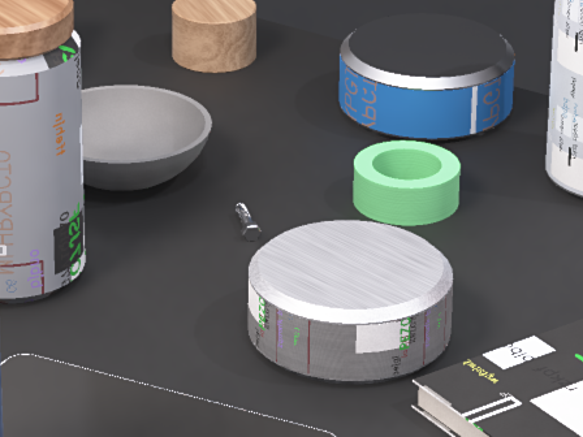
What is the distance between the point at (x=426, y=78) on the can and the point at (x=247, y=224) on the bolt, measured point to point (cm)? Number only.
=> 13.2
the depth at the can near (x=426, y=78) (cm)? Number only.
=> 131.3
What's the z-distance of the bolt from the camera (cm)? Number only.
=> 123.7
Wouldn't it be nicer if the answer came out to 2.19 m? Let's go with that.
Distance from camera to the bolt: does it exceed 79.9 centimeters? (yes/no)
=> Yes
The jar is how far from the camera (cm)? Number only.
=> 114.8
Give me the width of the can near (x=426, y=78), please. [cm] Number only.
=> 8.3
